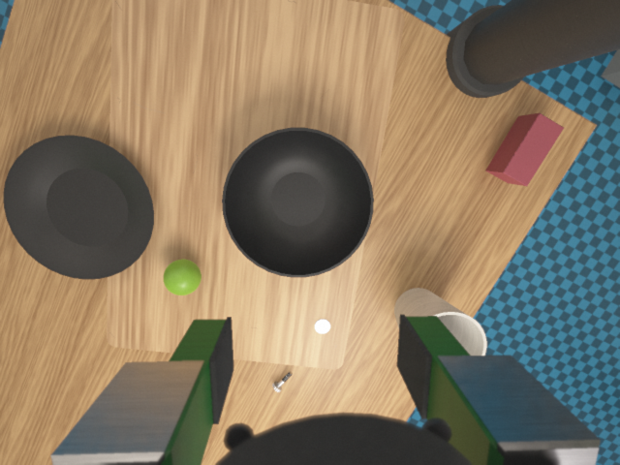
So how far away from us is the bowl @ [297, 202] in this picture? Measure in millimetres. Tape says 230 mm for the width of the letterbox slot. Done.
427
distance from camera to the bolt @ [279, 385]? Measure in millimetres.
476
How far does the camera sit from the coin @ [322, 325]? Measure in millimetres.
467
